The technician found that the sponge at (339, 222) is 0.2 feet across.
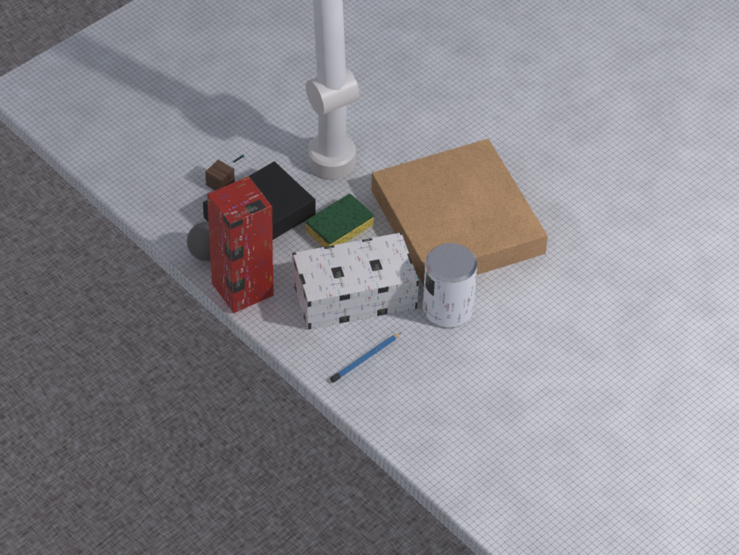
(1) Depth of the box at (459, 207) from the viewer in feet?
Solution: 10.9
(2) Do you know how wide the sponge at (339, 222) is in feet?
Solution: 0.2
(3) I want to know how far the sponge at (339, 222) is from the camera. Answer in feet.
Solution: 10.9
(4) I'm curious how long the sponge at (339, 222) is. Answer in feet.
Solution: 0.3
